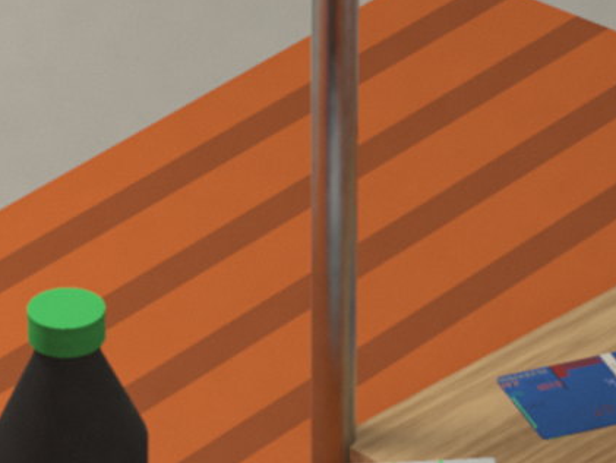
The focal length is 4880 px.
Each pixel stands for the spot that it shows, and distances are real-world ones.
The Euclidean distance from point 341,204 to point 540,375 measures 16cm.
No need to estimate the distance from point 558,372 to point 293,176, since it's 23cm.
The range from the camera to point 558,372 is 218cm.
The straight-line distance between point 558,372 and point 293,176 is 23cm.
